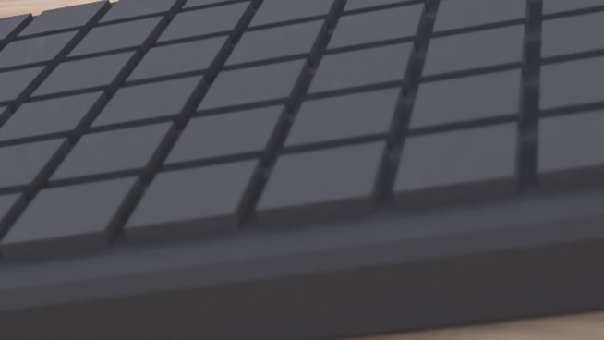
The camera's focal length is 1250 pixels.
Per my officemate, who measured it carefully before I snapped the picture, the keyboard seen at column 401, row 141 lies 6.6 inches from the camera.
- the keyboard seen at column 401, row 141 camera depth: 6.6 inches.
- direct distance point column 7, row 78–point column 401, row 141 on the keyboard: 3.5 inches.
